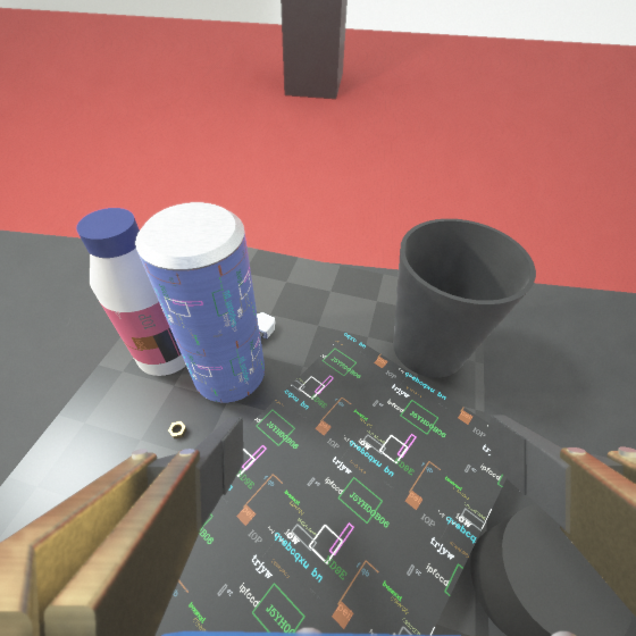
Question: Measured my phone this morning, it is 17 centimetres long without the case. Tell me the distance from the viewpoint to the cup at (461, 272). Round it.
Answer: ~28 centimetres

